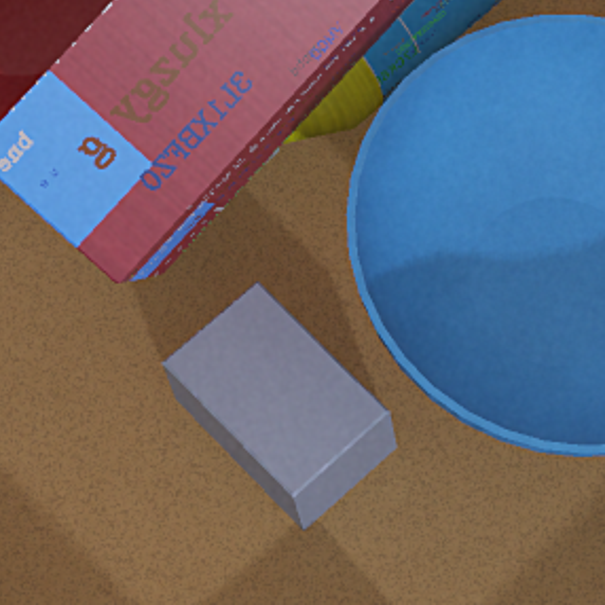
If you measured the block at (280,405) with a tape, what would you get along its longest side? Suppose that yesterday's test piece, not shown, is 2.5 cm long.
8.2 cm
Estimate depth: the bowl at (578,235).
105.5 cm
